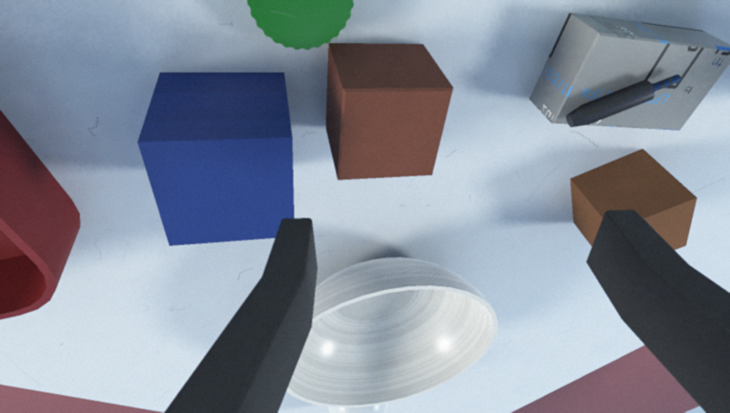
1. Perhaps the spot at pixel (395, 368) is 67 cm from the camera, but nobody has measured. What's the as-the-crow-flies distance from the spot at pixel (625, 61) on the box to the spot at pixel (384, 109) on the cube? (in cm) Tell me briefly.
About 11 cm.
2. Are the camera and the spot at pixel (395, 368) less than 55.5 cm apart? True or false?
True
